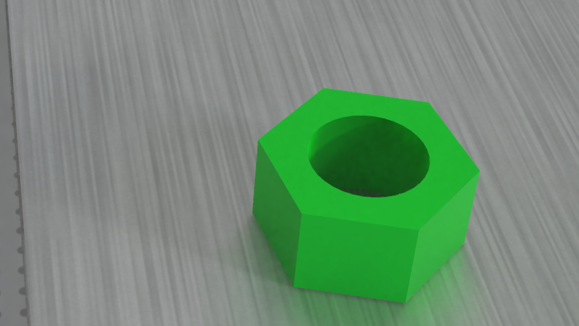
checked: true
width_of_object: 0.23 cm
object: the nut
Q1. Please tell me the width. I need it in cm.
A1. About 4.4 cm, going by the photo. Is 0.23 cm a typo?

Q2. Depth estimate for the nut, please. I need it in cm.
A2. 26.2 cm

